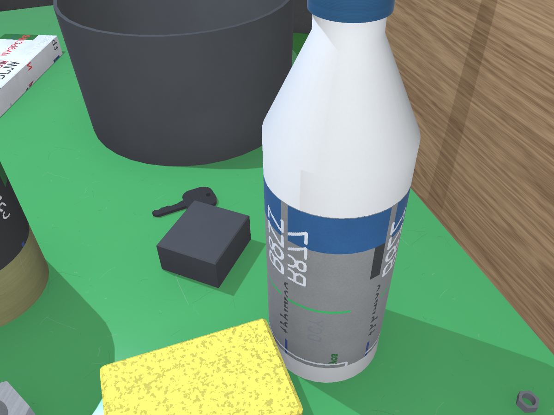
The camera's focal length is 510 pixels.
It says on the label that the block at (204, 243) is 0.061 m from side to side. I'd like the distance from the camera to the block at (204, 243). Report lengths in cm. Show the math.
Real size ≈ 6.1 cm (from the question)
Edges: (169, 230), (240, 254)
Size in the image = √((240 − 169)² + (254 − 230)²) = 75 px
Depth = focal length × real size ÷ size in the image = 510 × 6.1 ÷ 75 = 41.5 cm
